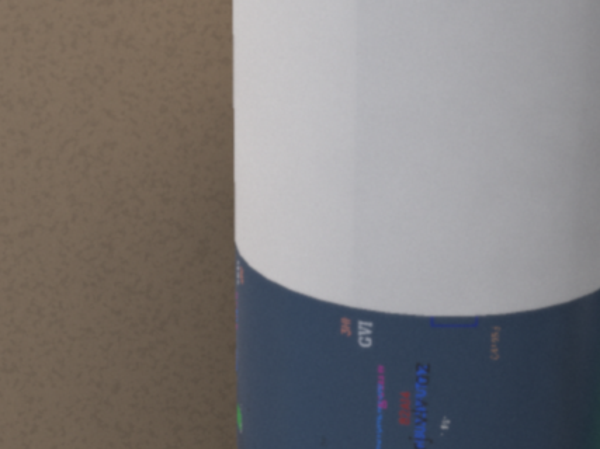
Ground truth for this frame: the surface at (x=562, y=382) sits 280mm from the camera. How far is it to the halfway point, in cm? 14 centimeters
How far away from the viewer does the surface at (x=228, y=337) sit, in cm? ~35.7 centimeters
